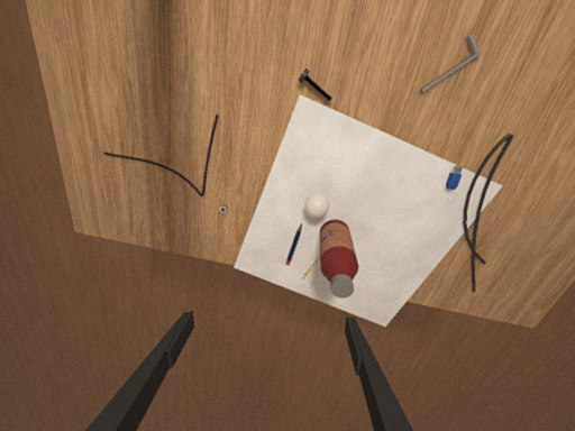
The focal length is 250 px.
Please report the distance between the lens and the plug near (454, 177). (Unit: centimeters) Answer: 40.4 centimetres
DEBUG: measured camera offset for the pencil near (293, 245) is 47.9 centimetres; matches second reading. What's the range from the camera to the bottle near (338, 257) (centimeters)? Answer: 35.4 centimetres
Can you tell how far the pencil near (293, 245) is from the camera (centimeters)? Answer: 47.9 centimetres
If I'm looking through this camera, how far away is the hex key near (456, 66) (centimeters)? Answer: 34 centimetres
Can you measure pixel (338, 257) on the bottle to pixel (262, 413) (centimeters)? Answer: 235 centimetres
